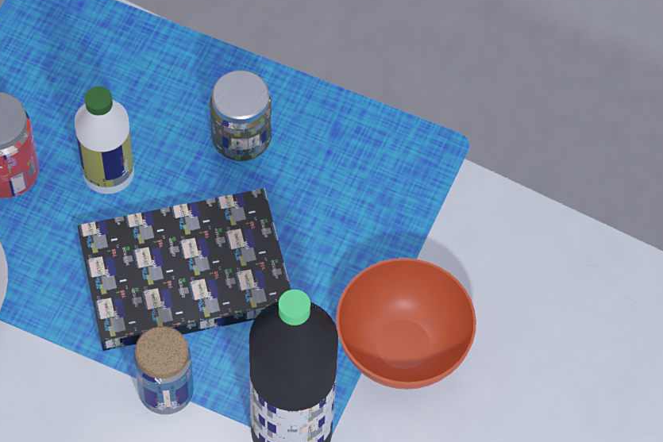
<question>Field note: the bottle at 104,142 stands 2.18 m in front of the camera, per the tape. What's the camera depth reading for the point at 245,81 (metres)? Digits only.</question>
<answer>2.24</answer>
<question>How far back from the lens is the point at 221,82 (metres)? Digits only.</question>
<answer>2.24</answer>
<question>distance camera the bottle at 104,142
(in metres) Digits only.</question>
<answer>2.18</answer>
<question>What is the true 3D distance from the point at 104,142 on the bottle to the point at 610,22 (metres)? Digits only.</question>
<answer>1.17</answer>
